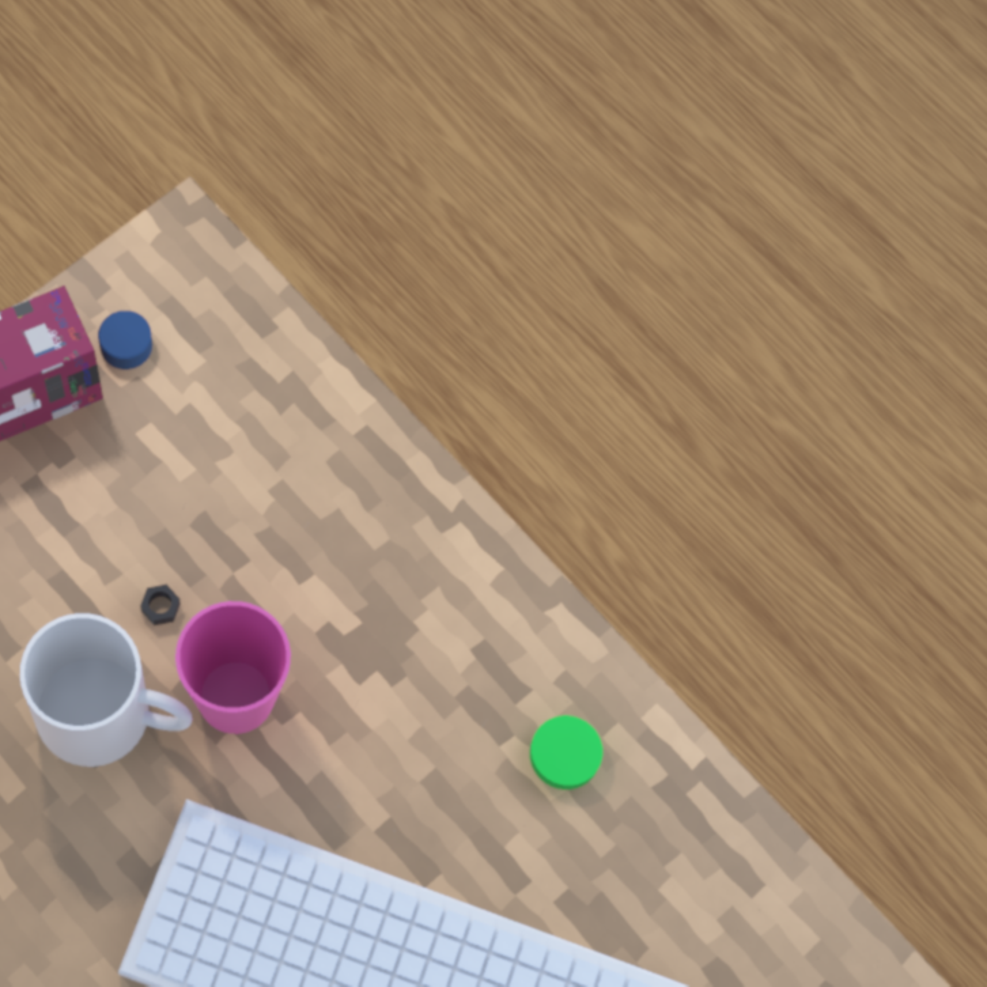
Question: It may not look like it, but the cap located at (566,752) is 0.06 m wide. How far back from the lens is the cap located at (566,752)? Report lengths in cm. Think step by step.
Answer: True size = 6.0 cm (from the question)
Edges: (535, 737), (597, 768)
Size in the image = √((597 - 535)² + (768 - 737)²) = 69 px
Focal length ≈ 2370 px
Depth = focal length × true size / size in the image = 2370 × 6.0 / 69 = 206.1 cm
